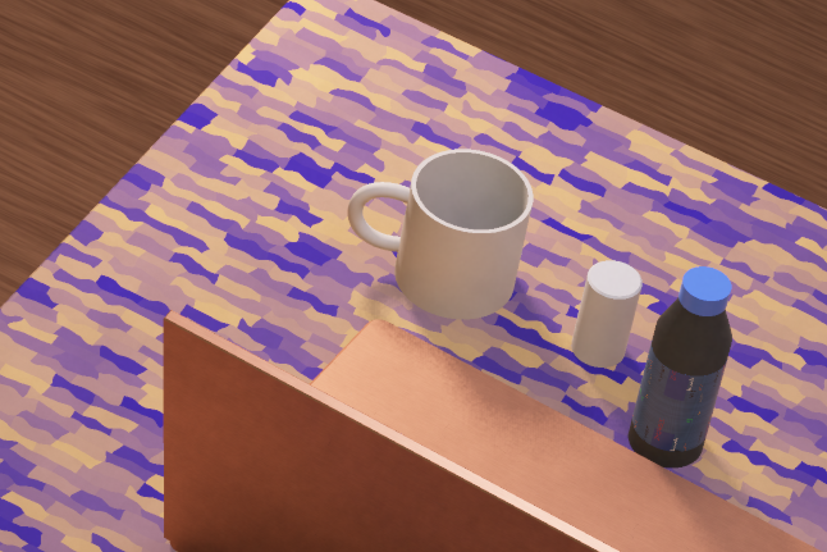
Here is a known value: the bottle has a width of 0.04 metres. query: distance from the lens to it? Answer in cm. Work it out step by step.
Real size ≈ 4.0 cm (your figure)
Edges: (648, 357), (721, 376)
Size in pixels = √((721 - 648)² + (376 - 357)²) = 75 px
Focal length ≈ 4570 px
Depth = focal length × real size / size in pixels = 4570 × 4.0 / 75 = 243.7 cm
